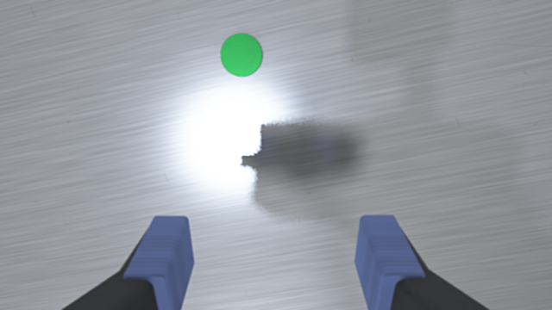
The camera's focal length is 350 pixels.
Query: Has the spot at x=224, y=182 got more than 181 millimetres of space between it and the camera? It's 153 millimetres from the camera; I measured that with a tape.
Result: No
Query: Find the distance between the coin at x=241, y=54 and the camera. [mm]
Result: 141 millimetres
